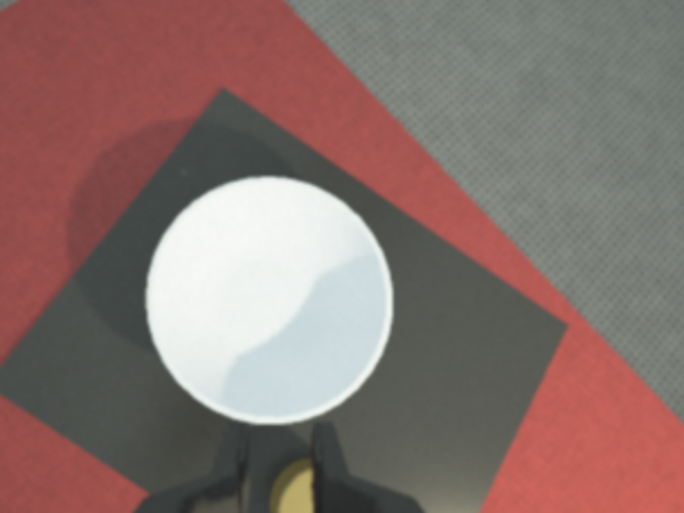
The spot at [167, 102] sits 39cm from the camera.
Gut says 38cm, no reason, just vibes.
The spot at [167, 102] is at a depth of 39cm.
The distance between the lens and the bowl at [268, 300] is 37cm.
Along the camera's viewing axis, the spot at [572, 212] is 156cm out.
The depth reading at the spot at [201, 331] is 35cm.
